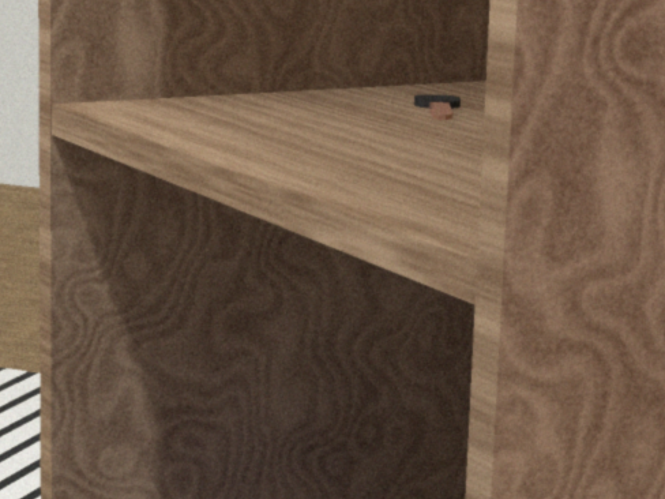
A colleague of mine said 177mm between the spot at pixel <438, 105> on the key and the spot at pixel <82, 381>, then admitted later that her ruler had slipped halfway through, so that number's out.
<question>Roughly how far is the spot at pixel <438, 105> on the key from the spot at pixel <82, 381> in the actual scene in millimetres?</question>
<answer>186</answer>
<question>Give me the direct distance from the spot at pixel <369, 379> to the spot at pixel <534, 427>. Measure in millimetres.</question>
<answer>356</answer>
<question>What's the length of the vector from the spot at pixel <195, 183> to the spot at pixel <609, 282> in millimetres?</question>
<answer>188</answer>
